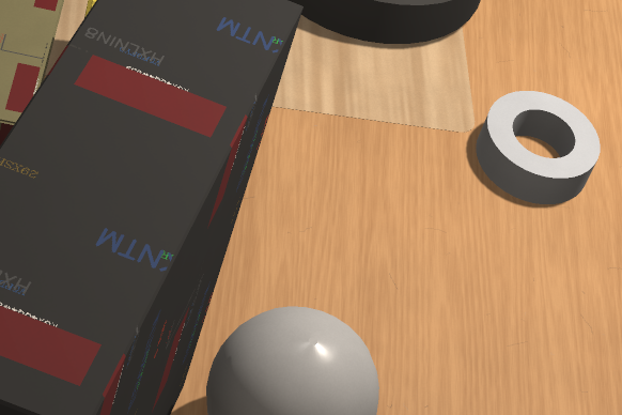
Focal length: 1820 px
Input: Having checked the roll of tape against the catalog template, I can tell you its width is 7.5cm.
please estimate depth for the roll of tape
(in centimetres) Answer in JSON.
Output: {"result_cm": 115.9}
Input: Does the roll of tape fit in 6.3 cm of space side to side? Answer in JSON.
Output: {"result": false}
